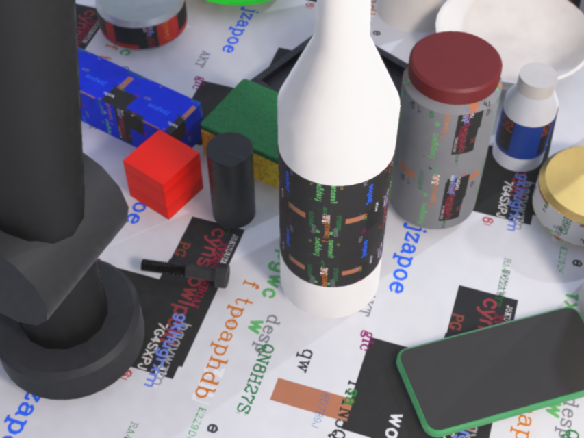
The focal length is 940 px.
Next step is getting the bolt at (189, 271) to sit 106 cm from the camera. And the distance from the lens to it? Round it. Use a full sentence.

The depth of the bolt at (189, 271) is 71 cm.

